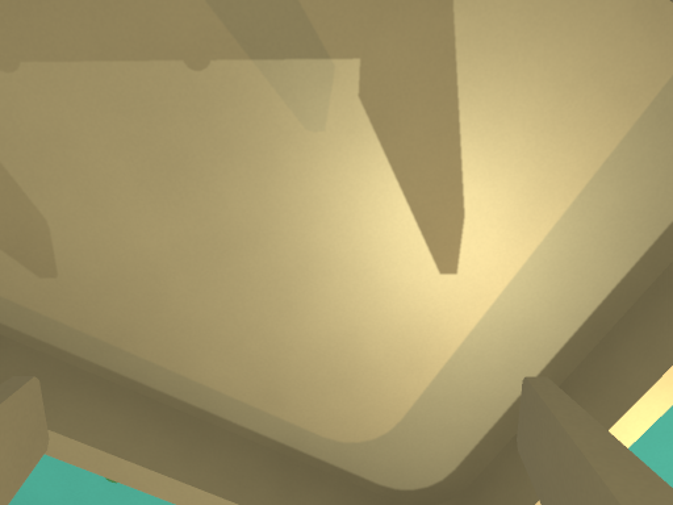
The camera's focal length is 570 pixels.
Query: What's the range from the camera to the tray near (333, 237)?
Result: Somewhere near 0.135m.
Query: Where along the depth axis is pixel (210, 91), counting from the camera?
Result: Pixel (210, 91) sits about 0.121m away.
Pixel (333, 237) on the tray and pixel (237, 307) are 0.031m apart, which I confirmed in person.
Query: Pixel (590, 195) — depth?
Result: The depth is 0.133m.
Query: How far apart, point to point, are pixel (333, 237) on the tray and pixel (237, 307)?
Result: No need to estimate: it's 0.031m.
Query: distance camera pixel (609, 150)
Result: Depth: 0.128m.
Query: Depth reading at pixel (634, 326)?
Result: Depth: 0.141m.
